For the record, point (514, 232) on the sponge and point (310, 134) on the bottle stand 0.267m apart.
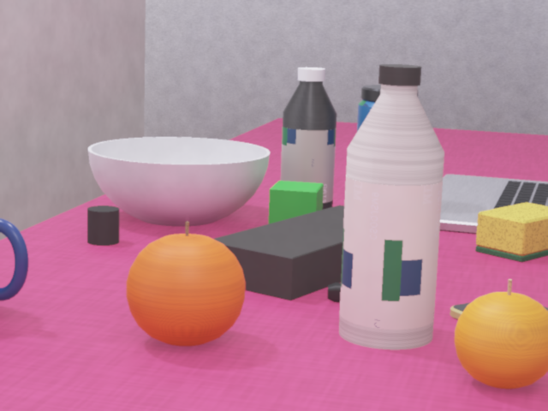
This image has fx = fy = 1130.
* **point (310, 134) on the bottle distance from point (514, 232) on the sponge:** 0.267m.
